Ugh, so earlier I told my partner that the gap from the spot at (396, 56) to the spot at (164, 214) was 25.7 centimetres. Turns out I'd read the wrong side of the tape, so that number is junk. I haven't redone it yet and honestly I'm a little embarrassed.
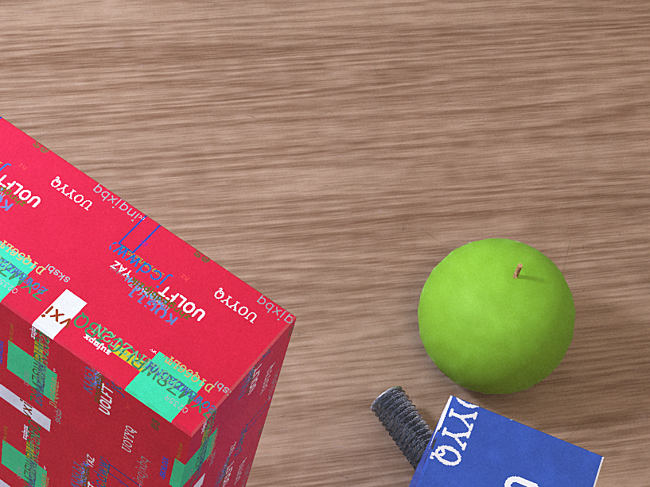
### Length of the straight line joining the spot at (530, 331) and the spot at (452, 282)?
approximately 4.7 centimetres

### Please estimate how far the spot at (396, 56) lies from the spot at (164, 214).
approximately 18.8 centimetres

